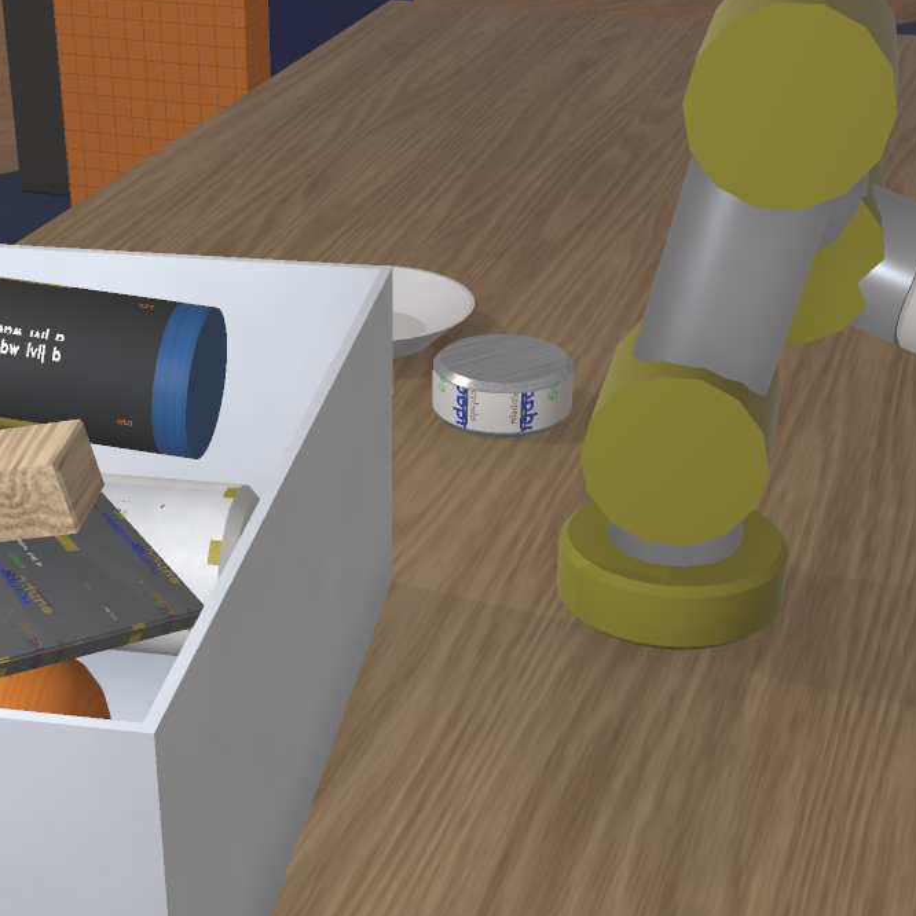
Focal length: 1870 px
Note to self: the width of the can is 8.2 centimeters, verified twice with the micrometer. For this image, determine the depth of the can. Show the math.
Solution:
Actual span ~ 8.2 cm (as stated)
Edges: (433, 385), (571, 385)
Apparent span = 571 - 433 = 138 px
Distance = focal length * actual span / apparent span = 1870 * 8.2 / 138 = 111.1 cm
